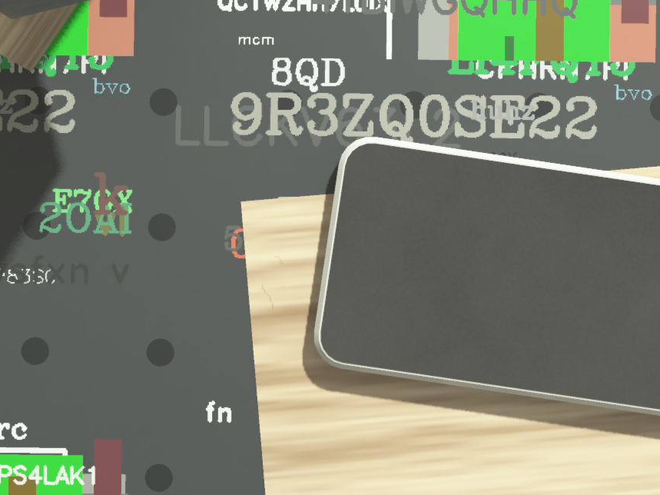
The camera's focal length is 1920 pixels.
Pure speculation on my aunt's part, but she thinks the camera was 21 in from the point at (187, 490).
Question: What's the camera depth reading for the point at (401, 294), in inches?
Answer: 22.9

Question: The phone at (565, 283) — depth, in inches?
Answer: 22.9

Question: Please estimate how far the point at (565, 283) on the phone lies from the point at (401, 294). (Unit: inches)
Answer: 2

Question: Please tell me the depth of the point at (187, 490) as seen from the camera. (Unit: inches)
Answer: 23.3

